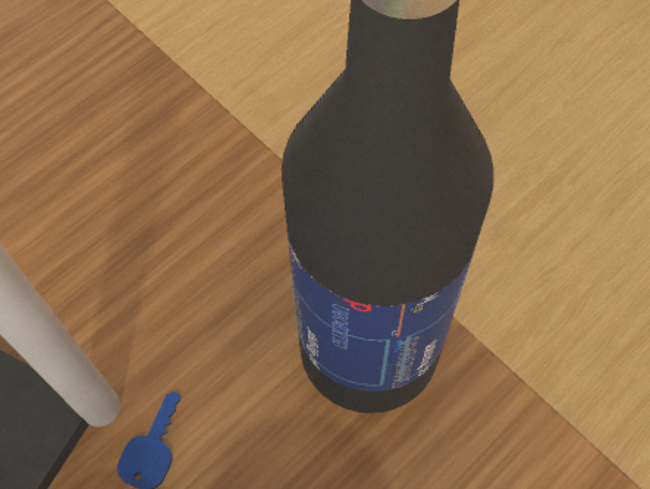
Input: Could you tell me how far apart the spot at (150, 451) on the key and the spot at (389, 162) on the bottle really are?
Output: Approx. 251mm
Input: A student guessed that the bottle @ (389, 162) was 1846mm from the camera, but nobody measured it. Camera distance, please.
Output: Approx. 270mm
